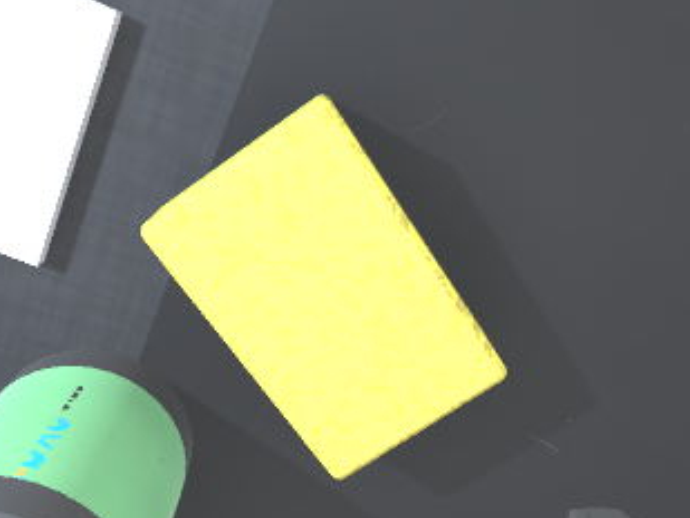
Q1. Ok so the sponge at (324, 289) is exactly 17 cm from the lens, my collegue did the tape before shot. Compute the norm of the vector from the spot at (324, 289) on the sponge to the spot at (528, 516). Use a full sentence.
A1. The straight-line distance between the spot at (324, 289) on the sponge and the spot at (528, 516) is 10.4 cm.

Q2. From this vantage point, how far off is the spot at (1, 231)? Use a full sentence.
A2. In camera coordinates, the spot at (1, 231) has a depth of 18.9 cm.

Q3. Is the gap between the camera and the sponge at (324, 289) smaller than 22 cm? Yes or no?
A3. Yes.

